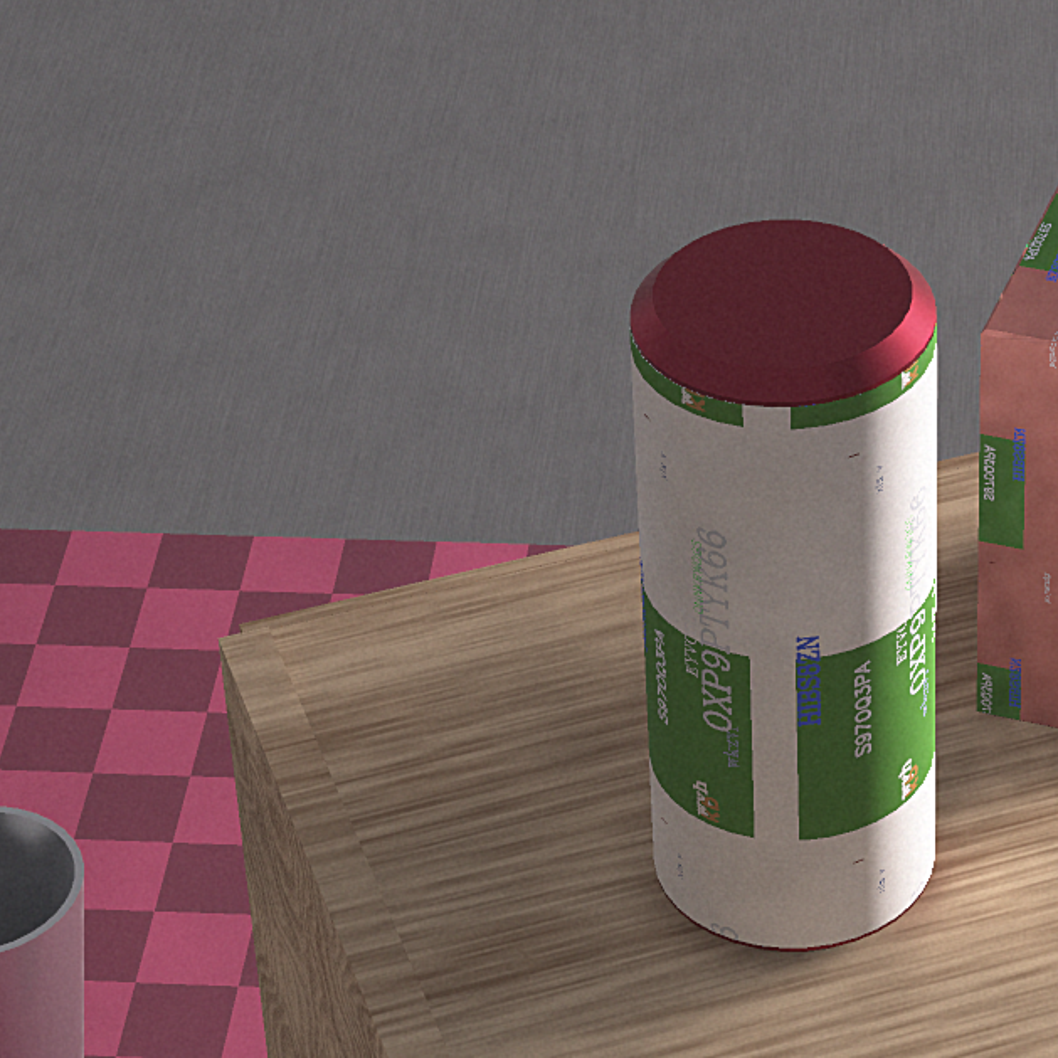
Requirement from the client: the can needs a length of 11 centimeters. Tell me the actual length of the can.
around 13.9 centimeters

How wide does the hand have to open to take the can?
around 5.2 centimeters

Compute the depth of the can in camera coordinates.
around 77.6 centimeters

